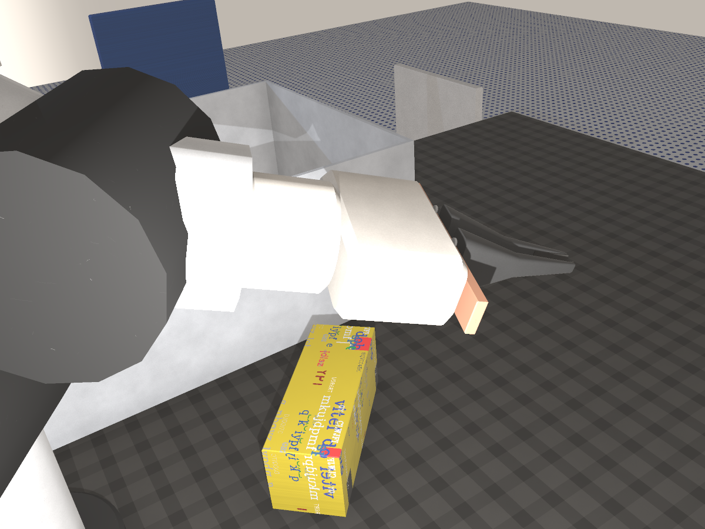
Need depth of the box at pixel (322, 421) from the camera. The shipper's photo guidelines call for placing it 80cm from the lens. 60.3cm
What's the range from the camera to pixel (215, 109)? 107cm
